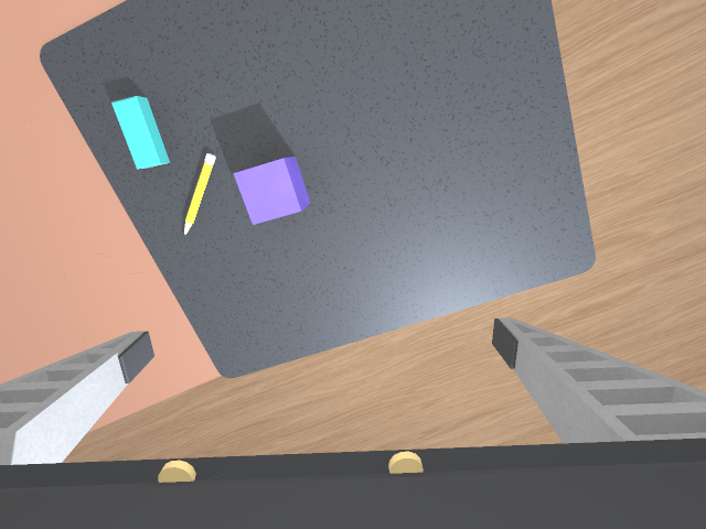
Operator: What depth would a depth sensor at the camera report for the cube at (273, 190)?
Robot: 28 cm
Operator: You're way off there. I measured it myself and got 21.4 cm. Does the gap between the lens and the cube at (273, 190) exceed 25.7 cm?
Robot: no
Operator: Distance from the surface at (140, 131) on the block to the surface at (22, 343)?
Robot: 22.9 cm
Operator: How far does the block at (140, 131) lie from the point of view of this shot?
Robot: 22.6 cm
